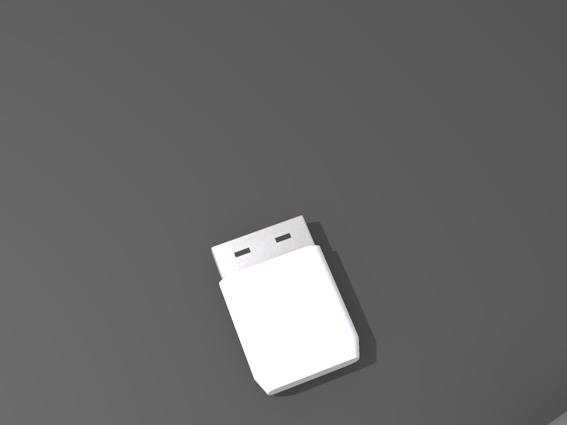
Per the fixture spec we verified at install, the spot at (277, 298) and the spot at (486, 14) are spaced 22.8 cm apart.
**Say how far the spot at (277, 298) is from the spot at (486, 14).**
From the spot at (277, 298) to the spot at (486, 14) it is 22.8 cm.

